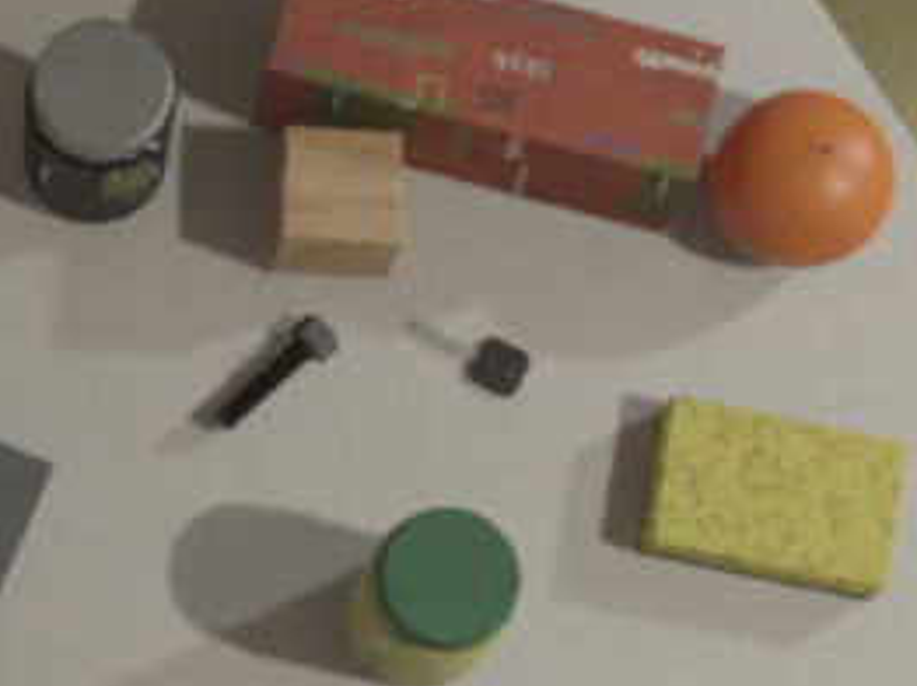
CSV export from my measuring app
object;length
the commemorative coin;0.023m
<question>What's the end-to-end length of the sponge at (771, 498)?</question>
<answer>0.11m</answer>
